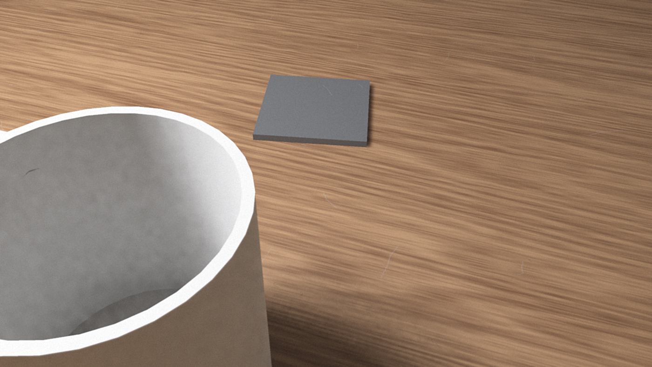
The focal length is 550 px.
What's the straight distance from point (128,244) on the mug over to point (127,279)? 0.7 in
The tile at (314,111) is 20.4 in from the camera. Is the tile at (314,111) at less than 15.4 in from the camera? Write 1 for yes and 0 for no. 0
